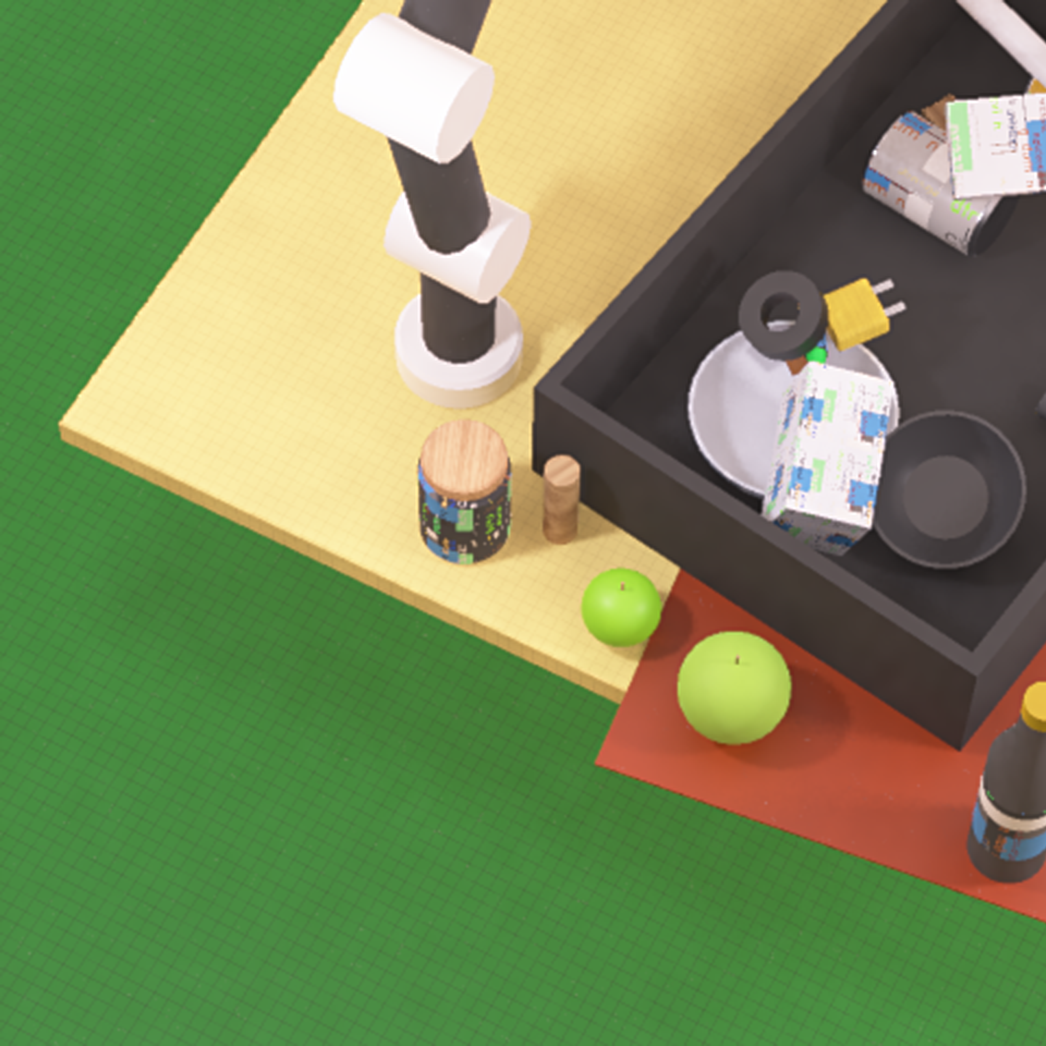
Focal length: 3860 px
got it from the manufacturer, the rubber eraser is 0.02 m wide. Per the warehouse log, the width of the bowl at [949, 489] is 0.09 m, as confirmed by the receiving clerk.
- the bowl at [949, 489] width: 0.09 m
